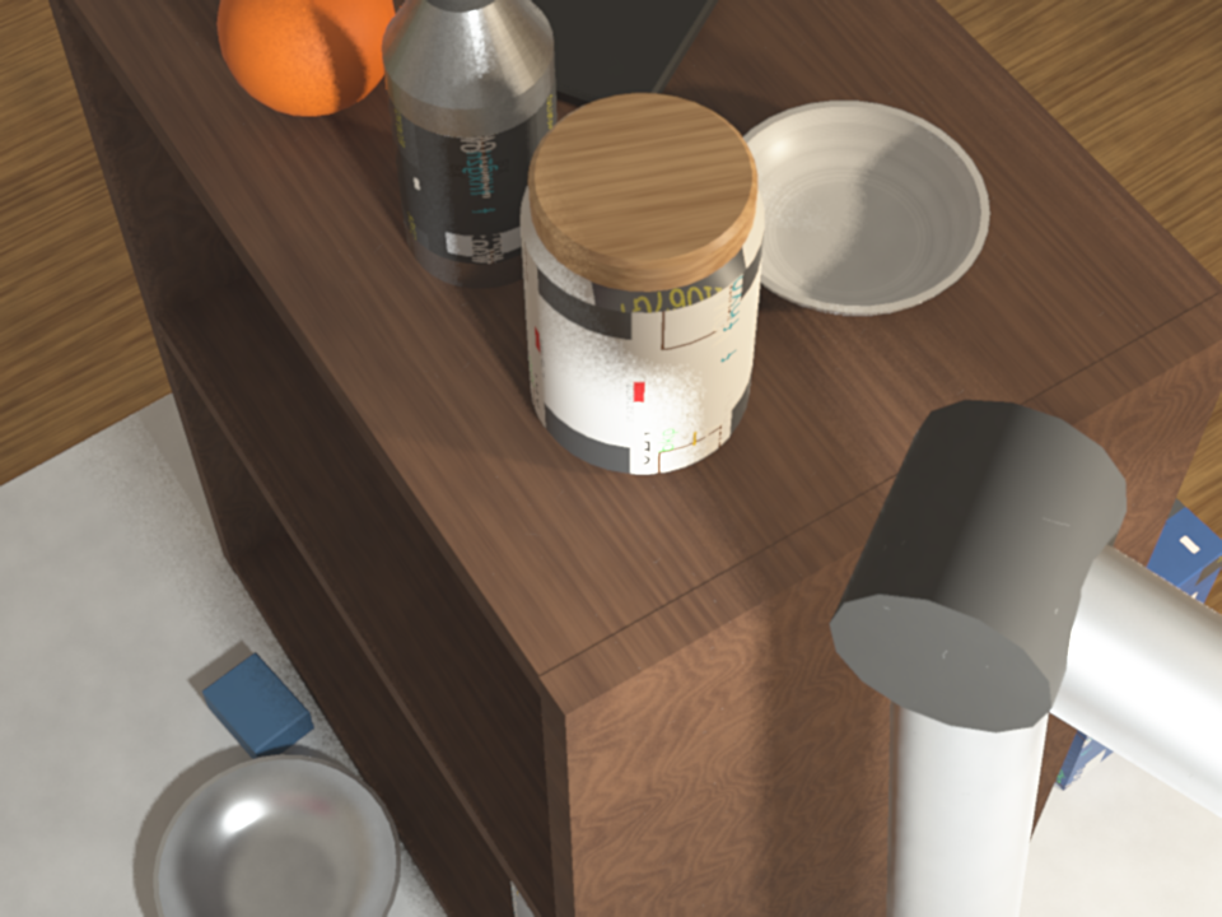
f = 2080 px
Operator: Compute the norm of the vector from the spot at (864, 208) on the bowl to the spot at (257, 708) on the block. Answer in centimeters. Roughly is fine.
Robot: 59 centimetres
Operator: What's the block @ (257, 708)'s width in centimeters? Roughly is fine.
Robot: 6 centimetres
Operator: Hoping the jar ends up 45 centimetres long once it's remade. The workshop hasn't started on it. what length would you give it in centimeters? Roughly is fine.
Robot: 13 centimetres
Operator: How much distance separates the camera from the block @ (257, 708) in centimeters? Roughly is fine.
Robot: 124 centimetres
